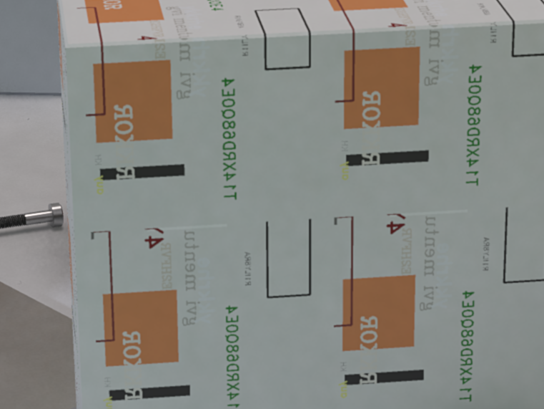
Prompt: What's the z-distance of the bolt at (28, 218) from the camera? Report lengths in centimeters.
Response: roughly 84.6 cm

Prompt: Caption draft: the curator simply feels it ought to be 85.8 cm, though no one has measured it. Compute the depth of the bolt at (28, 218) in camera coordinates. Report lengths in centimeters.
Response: roughly 84.6 cm

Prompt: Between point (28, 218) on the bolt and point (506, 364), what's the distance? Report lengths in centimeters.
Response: roughly 27.6 cm

